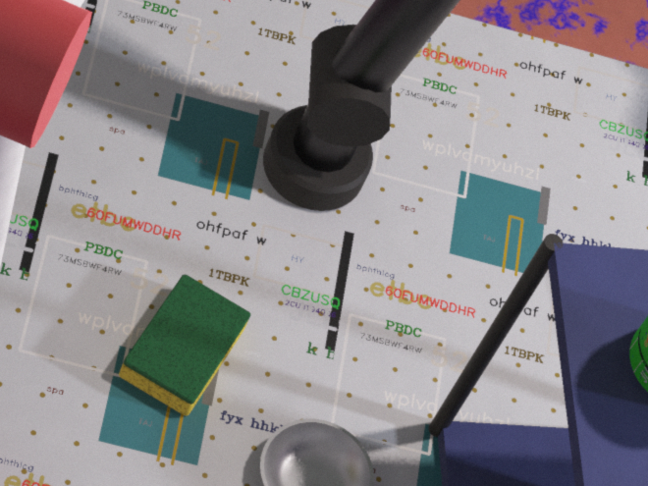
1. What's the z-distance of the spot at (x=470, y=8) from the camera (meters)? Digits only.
3.12
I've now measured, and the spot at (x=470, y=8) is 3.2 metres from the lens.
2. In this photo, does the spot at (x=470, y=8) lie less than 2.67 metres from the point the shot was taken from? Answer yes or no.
No
